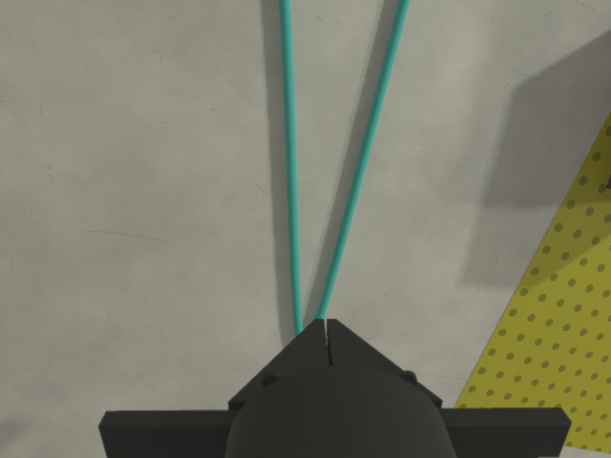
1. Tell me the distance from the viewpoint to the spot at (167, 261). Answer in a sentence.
The z-distance from the camera to the spot at (167, 261) is 8.6 inches.
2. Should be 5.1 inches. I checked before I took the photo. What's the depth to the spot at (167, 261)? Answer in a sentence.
Along the camera's viewing axis, the spot at (167, 261) is 5.1 inches out.
